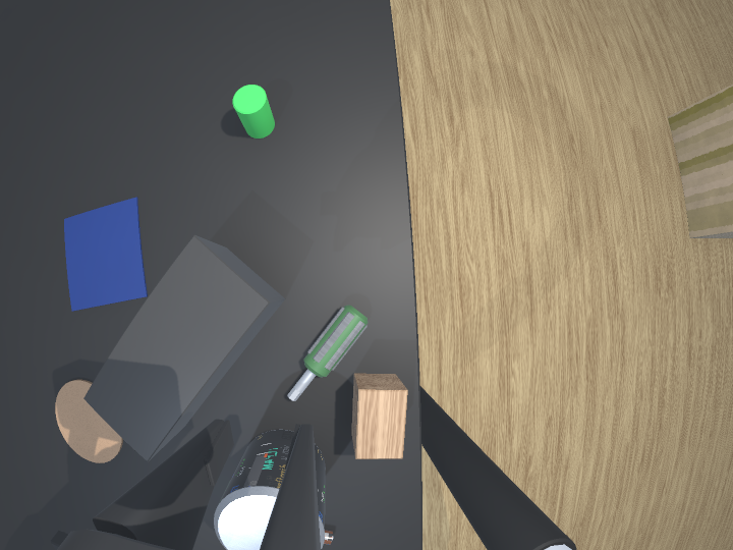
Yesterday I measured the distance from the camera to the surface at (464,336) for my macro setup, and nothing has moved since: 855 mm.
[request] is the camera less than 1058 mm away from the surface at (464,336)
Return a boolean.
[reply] True
